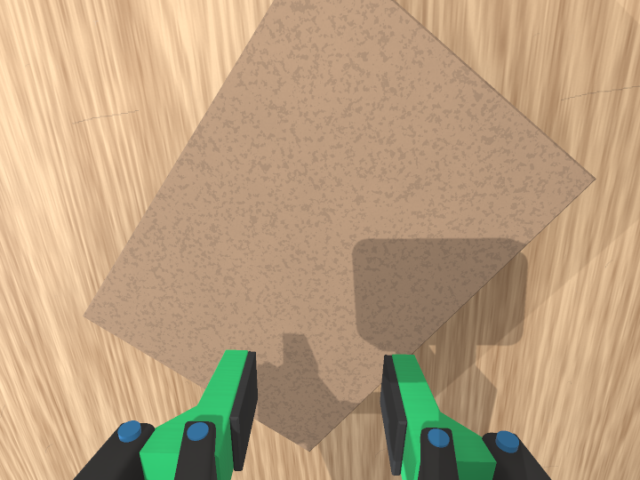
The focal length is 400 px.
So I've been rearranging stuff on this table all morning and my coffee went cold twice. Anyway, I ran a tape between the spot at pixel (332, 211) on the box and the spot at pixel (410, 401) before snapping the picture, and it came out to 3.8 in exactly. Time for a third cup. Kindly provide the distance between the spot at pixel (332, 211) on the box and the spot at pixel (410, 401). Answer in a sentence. It's 3.8 in.
